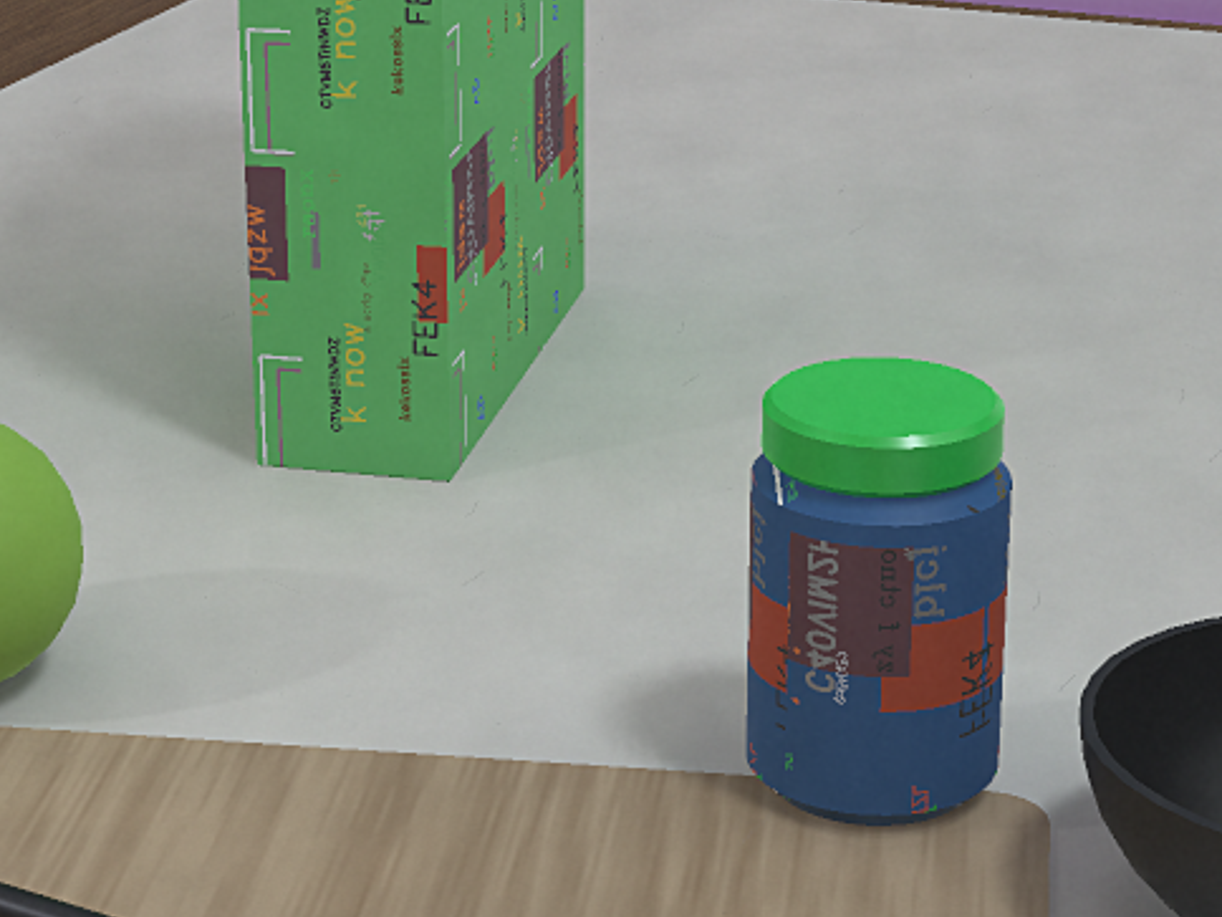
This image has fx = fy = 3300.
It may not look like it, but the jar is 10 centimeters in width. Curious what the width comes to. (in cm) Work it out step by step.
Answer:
Physical size = 10.0 cm (as stated)
No estimate is needed, so the answer is 10.0 cm.
